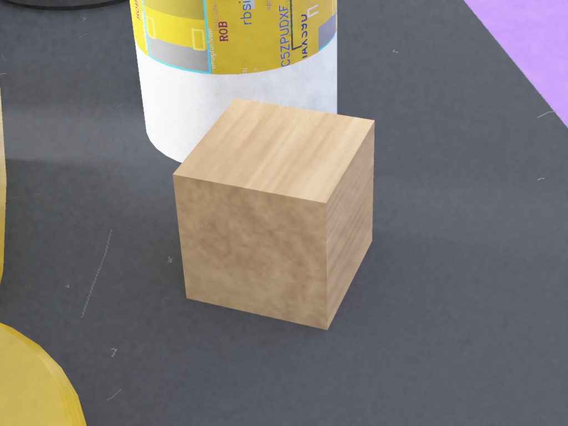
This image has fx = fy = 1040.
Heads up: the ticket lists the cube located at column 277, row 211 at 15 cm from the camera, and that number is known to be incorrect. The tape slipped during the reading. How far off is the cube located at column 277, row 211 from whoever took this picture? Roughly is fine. 29 cm
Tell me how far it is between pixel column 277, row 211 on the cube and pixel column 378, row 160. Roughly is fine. 10 cm
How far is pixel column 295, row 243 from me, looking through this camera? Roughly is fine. 30 cm
